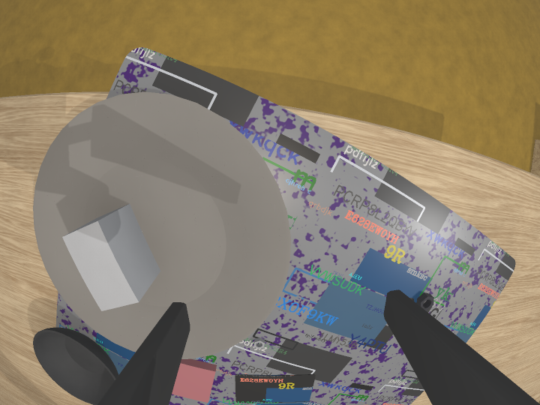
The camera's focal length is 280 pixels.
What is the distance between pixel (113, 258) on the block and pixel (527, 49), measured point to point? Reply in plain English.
The distance is about 1737 mm.
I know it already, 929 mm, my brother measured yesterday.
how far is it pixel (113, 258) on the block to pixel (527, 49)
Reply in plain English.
I get 929 mm.
